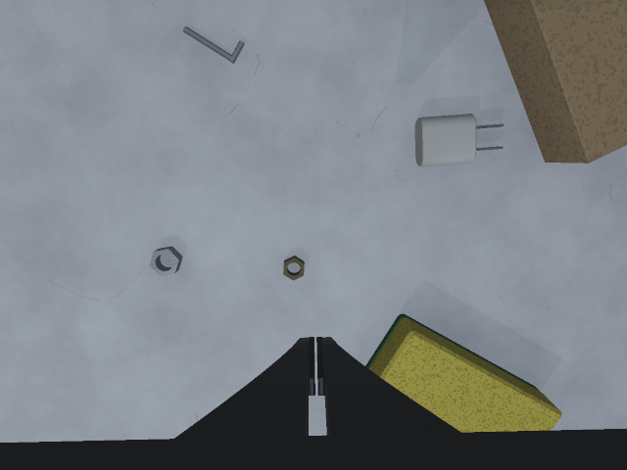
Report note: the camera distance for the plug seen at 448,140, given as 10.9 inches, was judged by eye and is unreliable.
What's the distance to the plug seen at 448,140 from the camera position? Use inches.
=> 9.1
